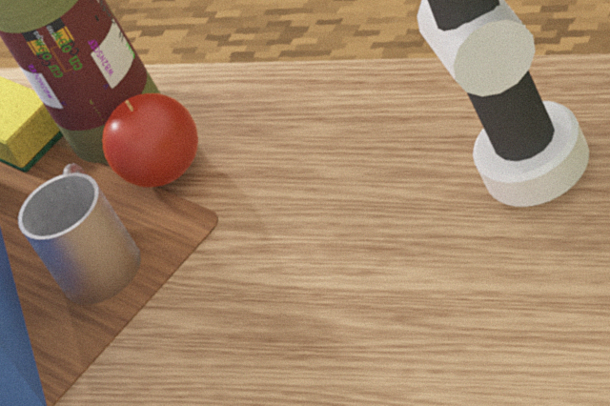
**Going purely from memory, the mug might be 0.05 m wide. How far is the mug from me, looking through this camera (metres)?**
1.82

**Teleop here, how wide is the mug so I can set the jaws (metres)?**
0.07

